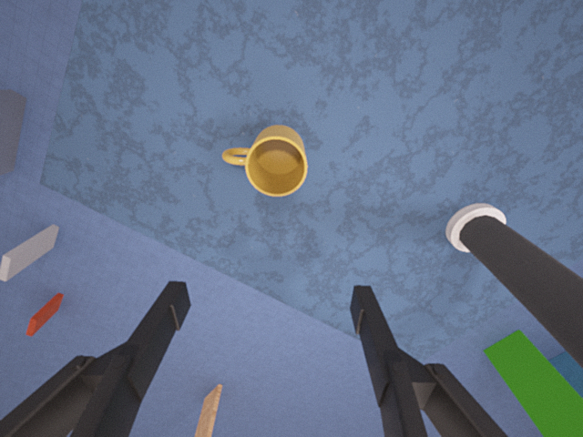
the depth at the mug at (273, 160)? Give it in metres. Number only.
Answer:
0.396
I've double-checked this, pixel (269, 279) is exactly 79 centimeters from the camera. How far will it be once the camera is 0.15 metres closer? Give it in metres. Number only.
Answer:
0.64
